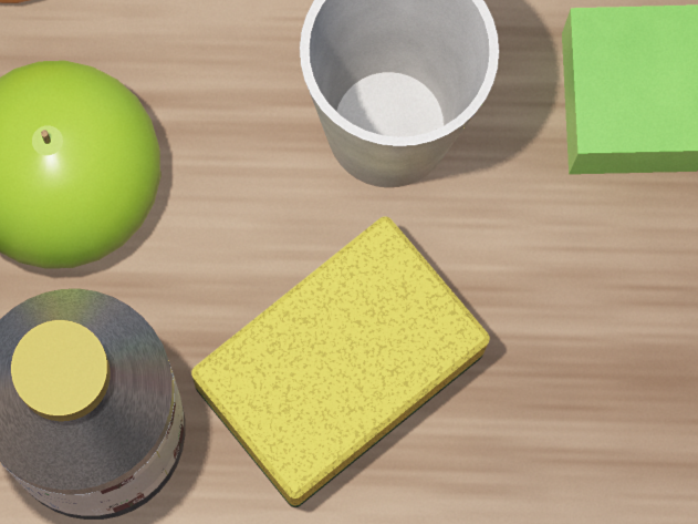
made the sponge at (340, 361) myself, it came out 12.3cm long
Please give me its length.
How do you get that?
Real size = 12.3 cm, as given
So the length is 12.3 cm.
